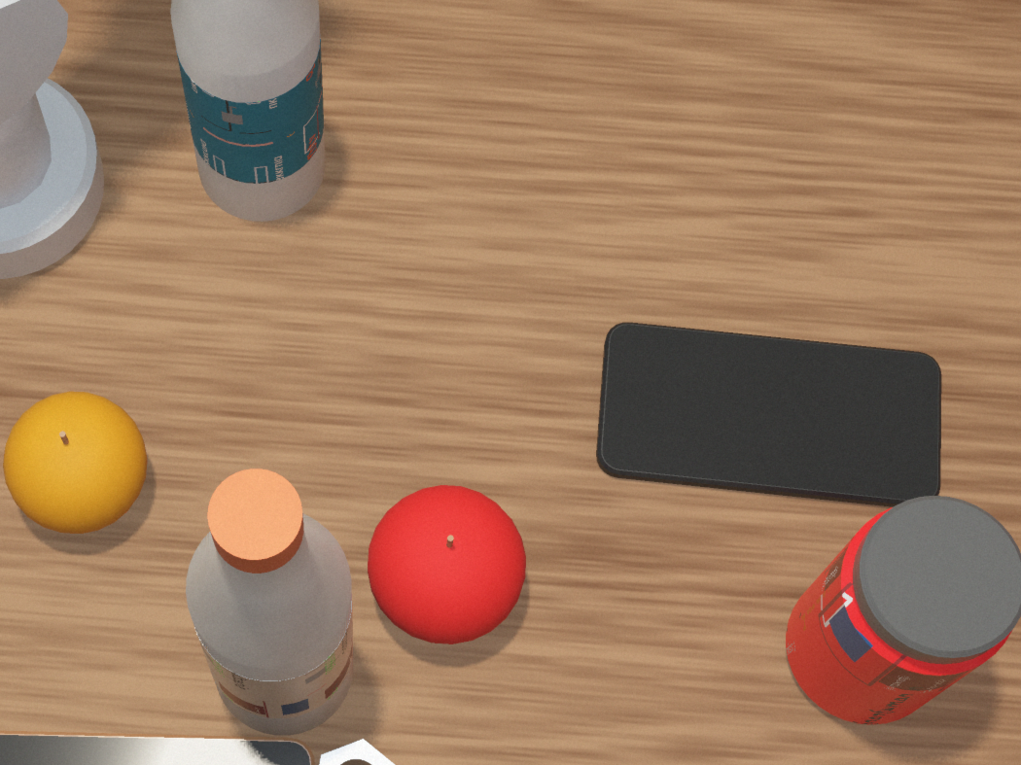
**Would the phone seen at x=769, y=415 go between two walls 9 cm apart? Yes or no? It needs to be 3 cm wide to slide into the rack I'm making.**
yes

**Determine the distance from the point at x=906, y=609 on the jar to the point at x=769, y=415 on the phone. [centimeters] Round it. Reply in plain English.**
Looks like 17 cm.

